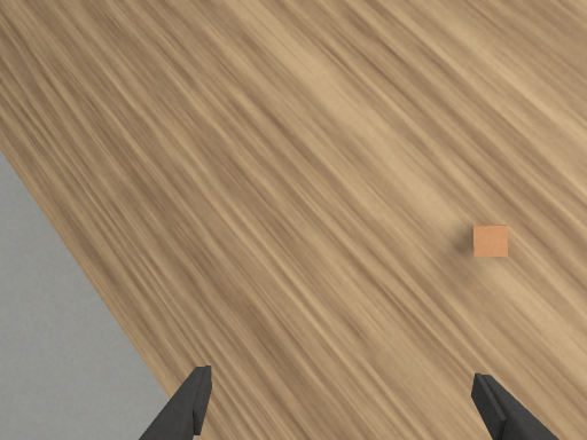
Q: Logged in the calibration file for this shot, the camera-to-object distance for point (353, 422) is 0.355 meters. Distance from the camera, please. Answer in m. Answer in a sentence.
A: The stated value is 0.355 meters.
